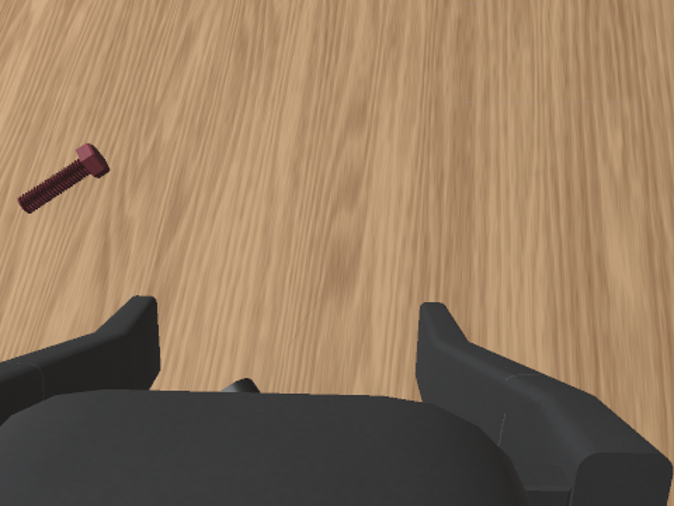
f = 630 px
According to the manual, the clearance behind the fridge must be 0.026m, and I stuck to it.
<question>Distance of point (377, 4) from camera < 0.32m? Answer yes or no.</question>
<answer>yes</answer>
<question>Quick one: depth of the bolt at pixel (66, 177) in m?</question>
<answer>0.249</answer>
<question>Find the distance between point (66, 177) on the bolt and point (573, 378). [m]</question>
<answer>0.198</answer>
